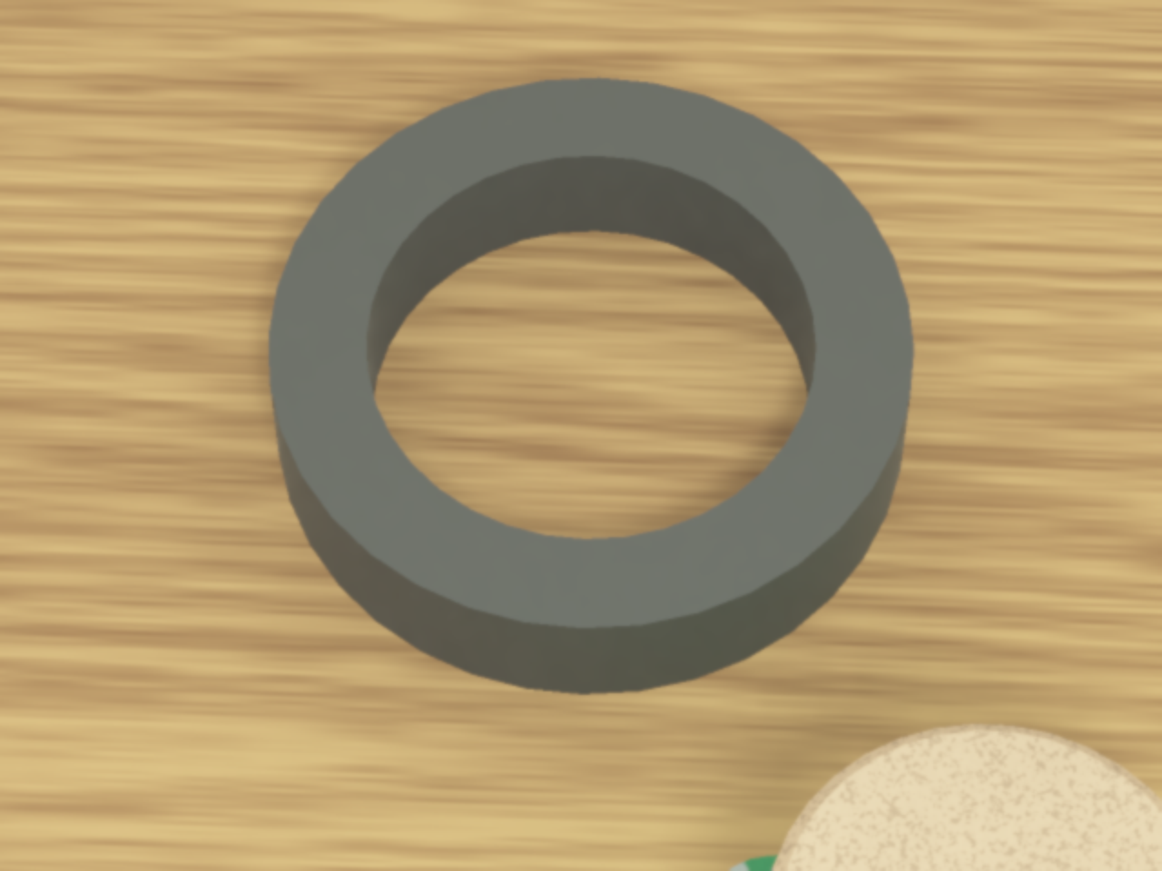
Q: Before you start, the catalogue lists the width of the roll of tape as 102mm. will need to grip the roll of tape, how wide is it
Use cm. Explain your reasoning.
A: Real size = 10.2 cm (as stated)
So the width is 10.2 cm.
